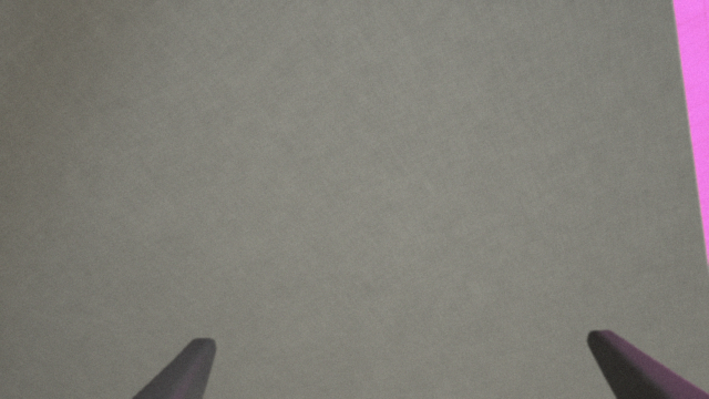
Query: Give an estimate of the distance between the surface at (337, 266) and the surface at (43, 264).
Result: 20.1 cm
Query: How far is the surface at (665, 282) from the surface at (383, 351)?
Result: 22.3 cm
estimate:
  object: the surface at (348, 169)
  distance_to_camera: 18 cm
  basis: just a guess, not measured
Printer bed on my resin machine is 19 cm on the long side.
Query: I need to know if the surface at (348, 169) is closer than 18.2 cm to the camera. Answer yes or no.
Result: No
